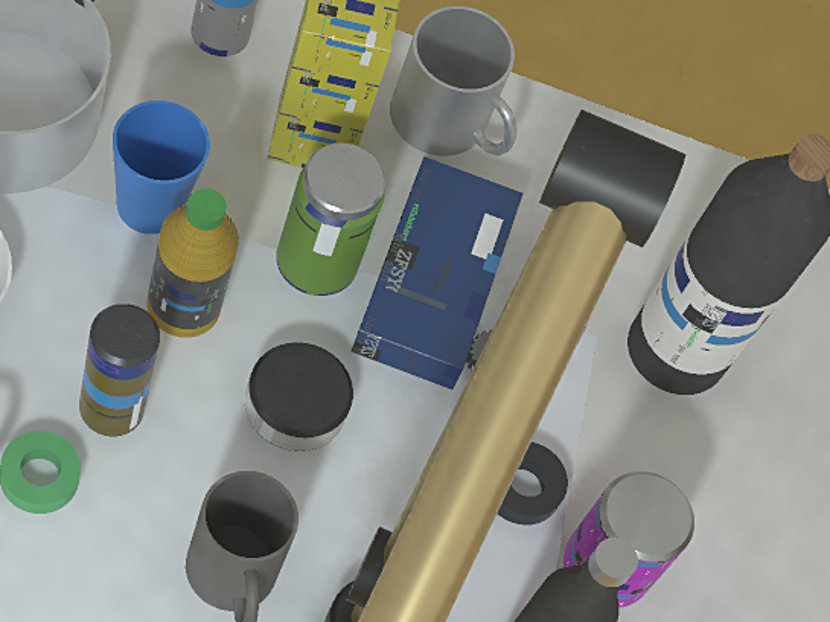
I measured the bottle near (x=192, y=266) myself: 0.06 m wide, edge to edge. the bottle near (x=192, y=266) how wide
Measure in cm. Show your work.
Actual size ≈ 6.0 cm (given)
There's nothing to calculate: the width is 6.0 cm.
